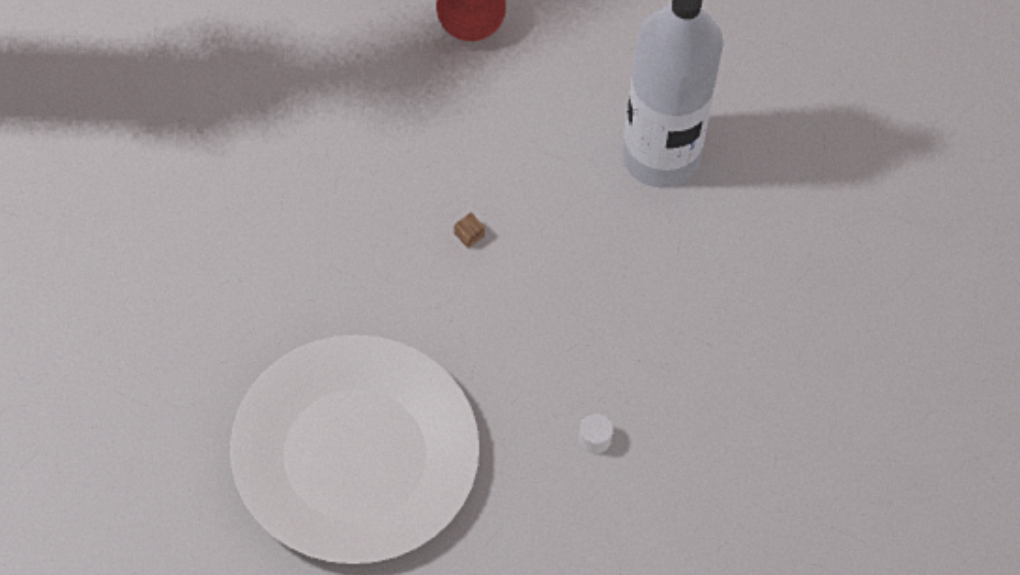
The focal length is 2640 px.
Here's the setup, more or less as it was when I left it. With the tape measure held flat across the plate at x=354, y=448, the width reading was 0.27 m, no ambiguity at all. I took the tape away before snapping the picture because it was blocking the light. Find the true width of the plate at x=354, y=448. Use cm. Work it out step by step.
Real span = 27.0 cm (from the question)
So the width is 27.0 cm.
